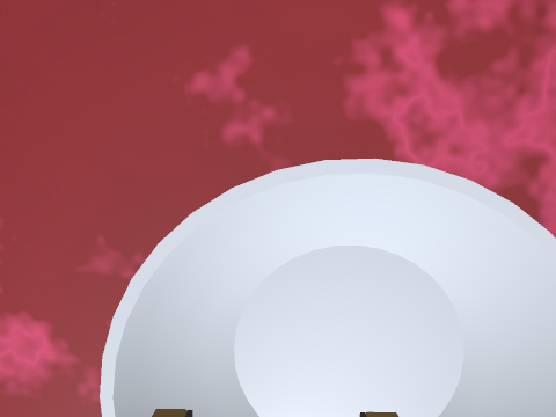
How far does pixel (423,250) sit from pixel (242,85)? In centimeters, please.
The distance from pixel (242,85) to pixel (423,250) is 6 cm.

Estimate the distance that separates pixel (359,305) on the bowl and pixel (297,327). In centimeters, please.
Measured point to point, pixel (359,305) on the bowl and pixel (297,327) are 1.7 cm apart.

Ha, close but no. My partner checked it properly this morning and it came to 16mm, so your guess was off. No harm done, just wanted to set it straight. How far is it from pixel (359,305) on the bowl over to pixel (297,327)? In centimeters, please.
The distance from pixel (359,305) on the bowl to pixel (297,327) is 1.6 cm.

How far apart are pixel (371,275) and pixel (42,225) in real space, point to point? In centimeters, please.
A straight line from pixel (371,275) to pixel (42,225) would be 8 cm long.

